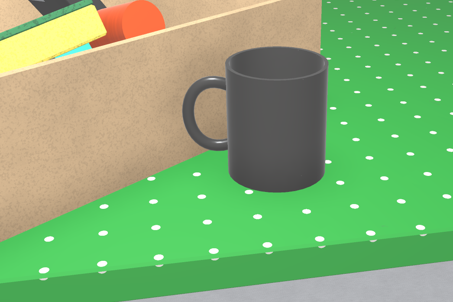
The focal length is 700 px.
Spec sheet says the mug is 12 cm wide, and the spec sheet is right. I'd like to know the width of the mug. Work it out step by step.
True span = 12.0 cm, as given
There's nothing to calculate: the width is 12.0 cm.
